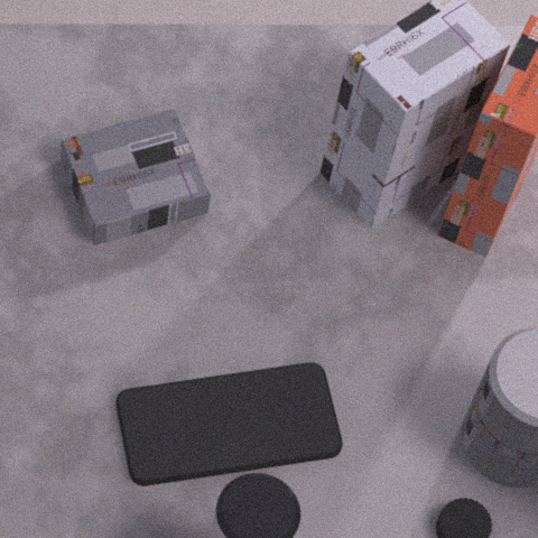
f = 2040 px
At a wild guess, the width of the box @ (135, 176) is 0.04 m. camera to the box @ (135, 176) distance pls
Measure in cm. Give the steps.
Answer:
Physical size ≈ 9.4 cm
Opposite edges: (74, 193), (196, 159)
Apparent size = √((196 − 74)² + (193 − 159)²) = 127 px
Depth = focal length × physical size ÷ apparent size = 2040 × 9.4 ÷ 127 = 151.0 cm
